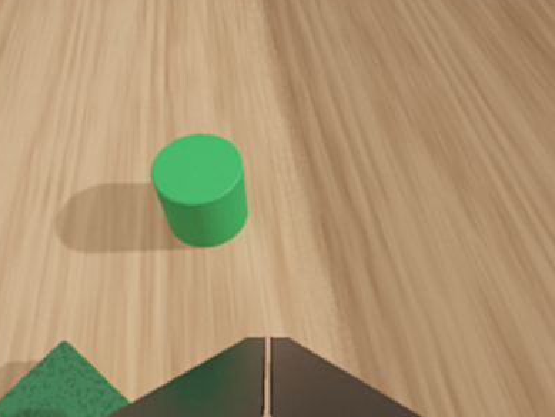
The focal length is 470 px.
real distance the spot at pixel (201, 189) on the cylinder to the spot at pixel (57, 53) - 225 millimeters
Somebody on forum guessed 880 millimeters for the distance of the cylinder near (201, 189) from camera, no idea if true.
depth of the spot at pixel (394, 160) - 304 millimeters
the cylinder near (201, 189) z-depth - 237 millimeters
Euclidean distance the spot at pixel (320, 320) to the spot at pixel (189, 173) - 102 millimeters
